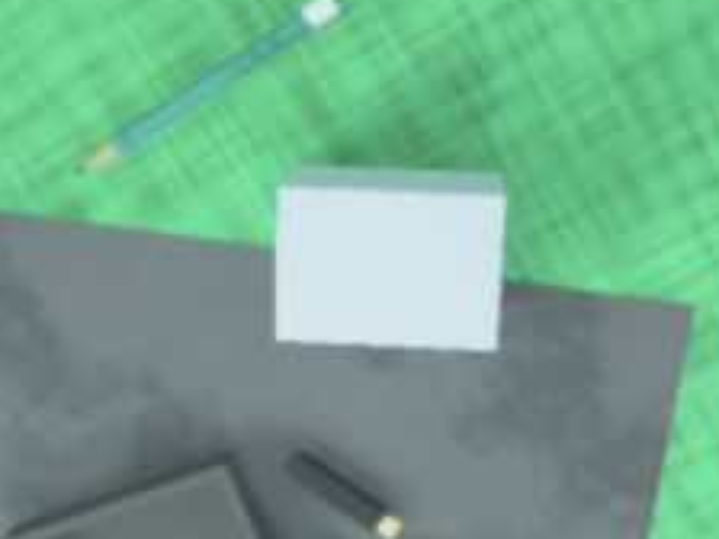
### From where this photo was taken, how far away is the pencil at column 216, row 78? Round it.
The pencil at column 216, row 78 has a depth from the camera of 41 cm.

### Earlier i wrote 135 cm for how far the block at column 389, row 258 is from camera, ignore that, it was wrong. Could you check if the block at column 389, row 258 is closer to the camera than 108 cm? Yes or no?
Yes

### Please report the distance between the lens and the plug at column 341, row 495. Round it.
Along the camera's viewing axis, the plug at column 341, row 495 is 44 cm out.

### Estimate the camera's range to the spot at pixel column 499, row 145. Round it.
Relative to the camera, the spot at pixel column 499, row 145 sits at a depth of 42 cm.

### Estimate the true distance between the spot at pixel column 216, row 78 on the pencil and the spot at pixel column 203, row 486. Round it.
The vector from the spot at pixel column 216, row 78 on the pencil to the spot at pixel column 203, row 486 has a length of 15 cm.

